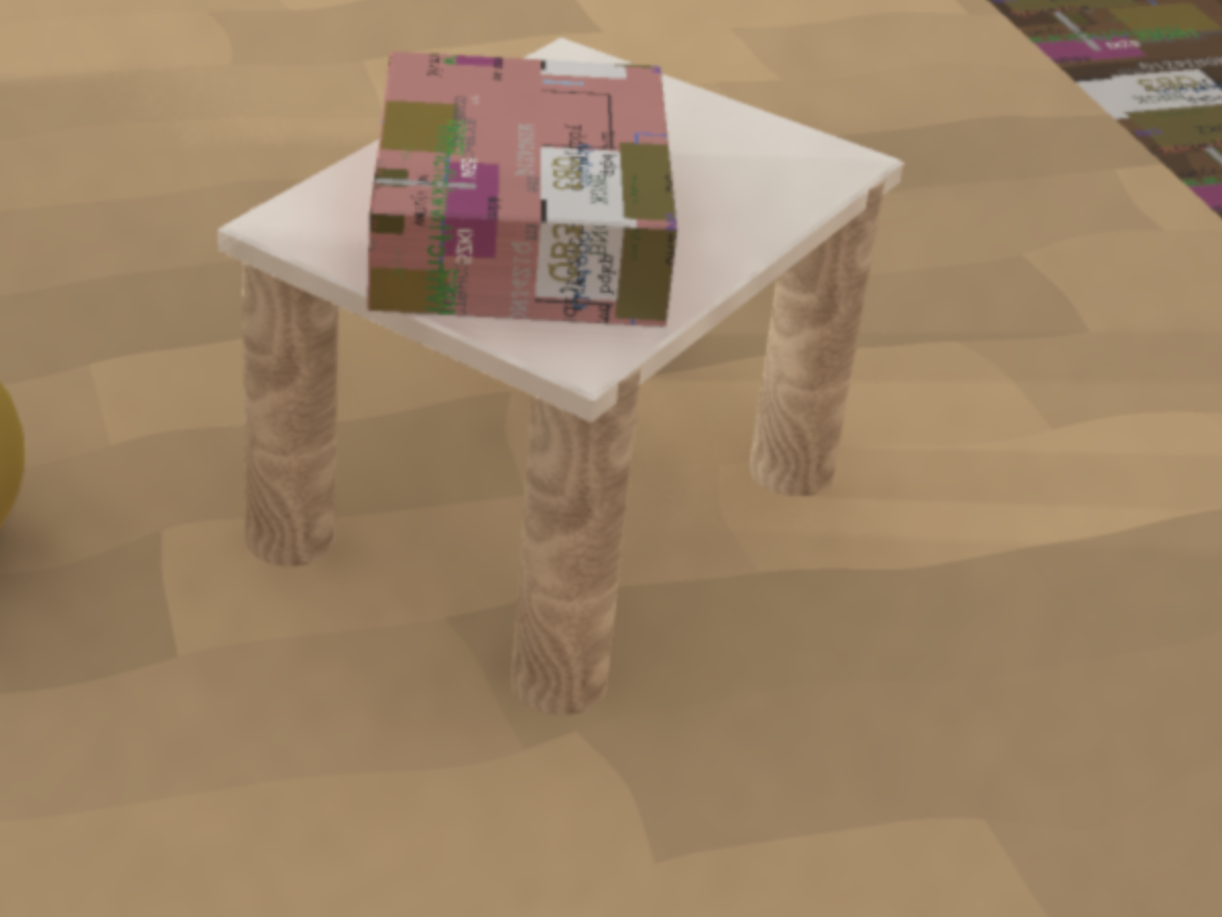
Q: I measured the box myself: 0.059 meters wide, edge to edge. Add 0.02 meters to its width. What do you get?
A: 0.079 meters
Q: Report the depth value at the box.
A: 0.432 meters
